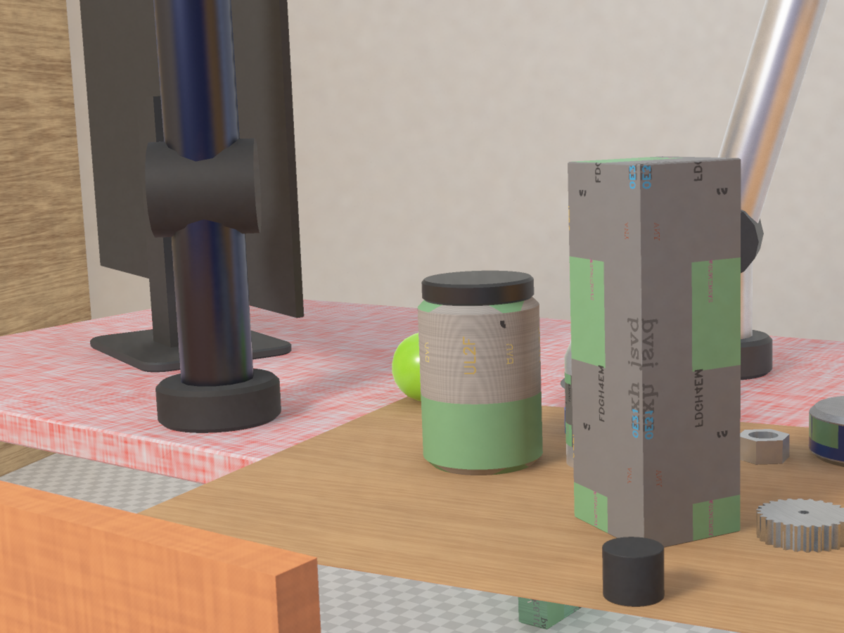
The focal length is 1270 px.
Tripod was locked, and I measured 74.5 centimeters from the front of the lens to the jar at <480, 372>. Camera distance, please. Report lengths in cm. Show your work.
Distance = 74.5 cm (given)
No estimate is needed, so the answer is 74.5 cm.
